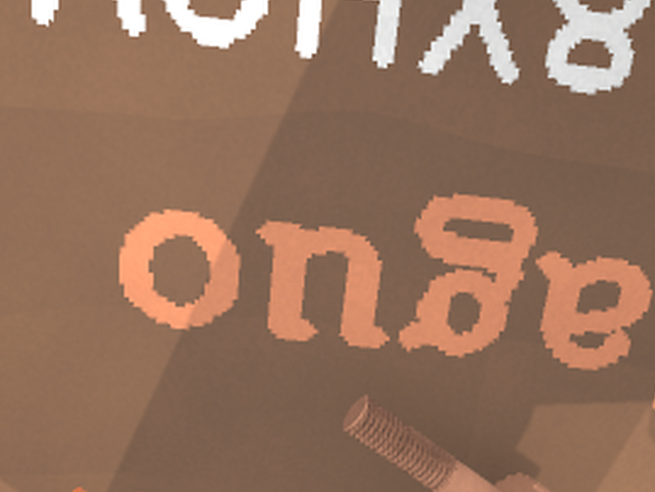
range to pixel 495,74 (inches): 4
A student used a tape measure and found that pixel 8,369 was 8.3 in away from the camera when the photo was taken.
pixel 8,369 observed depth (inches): 8.3
